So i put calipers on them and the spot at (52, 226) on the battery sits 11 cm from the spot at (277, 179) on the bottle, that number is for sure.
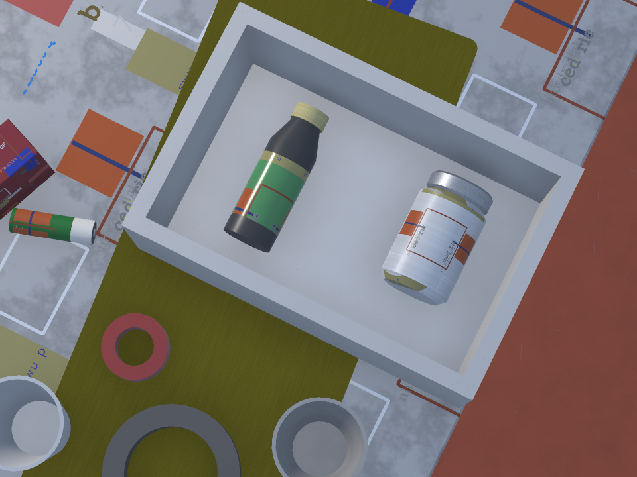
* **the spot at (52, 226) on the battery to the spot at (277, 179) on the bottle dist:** 11 cm
